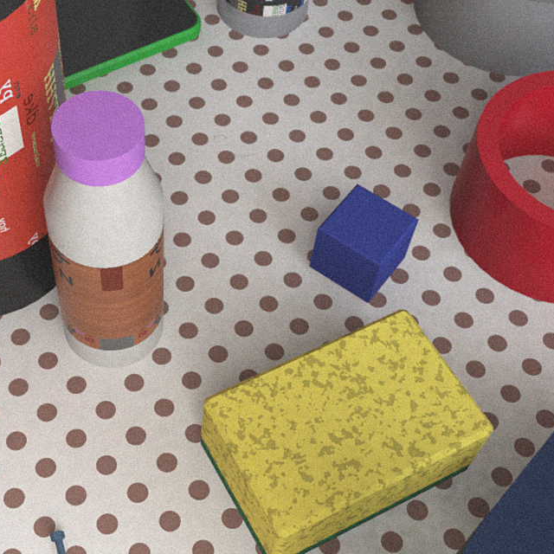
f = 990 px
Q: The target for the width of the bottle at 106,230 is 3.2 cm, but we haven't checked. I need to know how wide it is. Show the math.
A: Depth ≈ 34.9 cm
Opposite edges: (47, 229), (163, 229)
Size in pixels = 163 - 47 = 116 px
True size = depth * size in pixels / focal length = 34.9 * 116 / 990 = 4.1 cm
